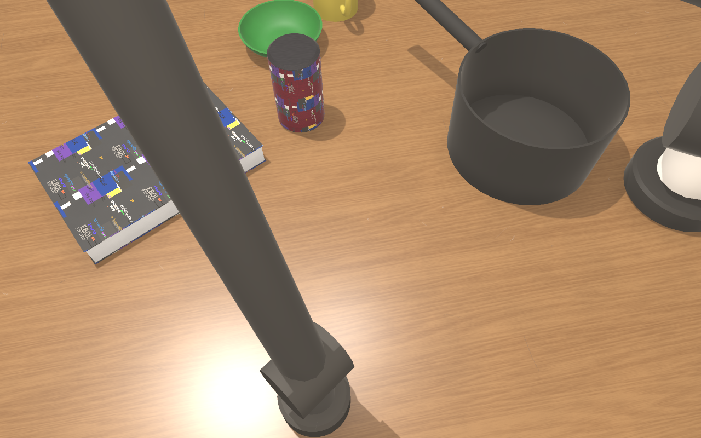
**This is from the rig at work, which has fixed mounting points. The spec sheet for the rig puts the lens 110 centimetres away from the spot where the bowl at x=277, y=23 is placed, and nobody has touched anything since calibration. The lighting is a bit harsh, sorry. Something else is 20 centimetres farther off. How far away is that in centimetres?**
130 centimetres

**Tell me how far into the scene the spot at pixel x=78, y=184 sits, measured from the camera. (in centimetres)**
roughly 85.1 centimetres

